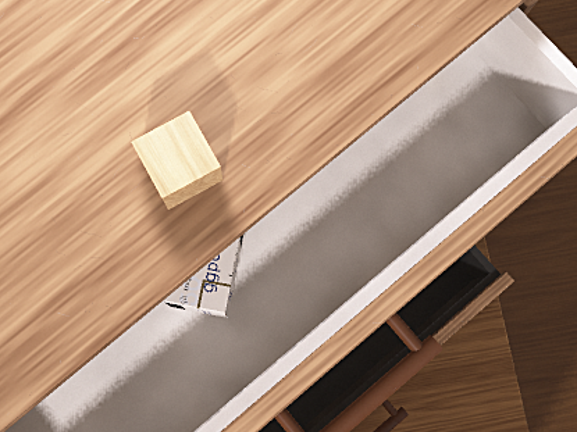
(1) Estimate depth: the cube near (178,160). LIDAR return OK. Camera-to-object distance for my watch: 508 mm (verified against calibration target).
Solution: Around 428 mm
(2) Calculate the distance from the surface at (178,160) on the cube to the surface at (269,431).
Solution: Around 569 mm
